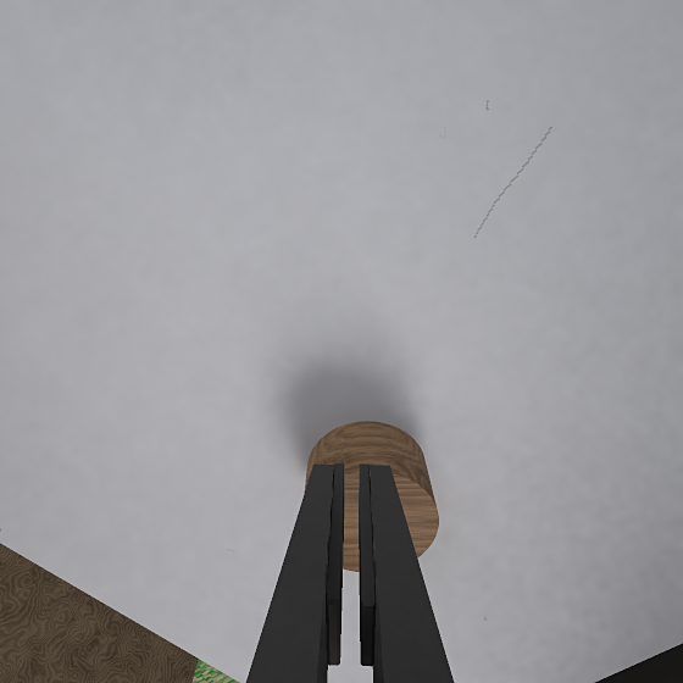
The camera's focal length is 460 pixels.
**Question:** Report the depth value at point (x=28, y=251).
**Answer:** Close to 174 mm.

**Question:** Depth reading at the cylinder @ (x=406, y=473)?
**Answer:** 180 mm.

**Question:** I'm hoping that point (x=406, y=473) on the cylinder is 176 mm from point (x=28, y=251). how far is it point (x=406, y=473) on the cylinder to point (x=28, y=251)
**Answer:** About 169 mm apart.

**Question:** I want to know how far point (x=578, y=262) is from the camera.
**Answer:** About 175 mm.

